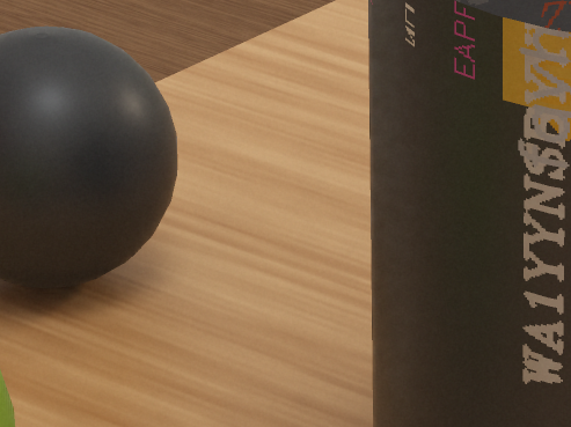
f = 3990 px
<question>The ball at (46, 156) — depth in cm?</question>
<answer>about 58.7 cm</answer>
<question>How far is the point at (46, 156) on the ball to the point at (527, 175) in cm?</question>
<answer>about 12.5 cm</answer>
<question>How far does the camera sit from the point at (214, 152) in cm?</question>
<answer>about 65.7 cm</answer>
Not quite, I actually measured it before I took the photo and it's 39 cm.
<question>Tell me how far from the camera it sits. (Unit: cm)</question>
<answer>39 cm</answer>
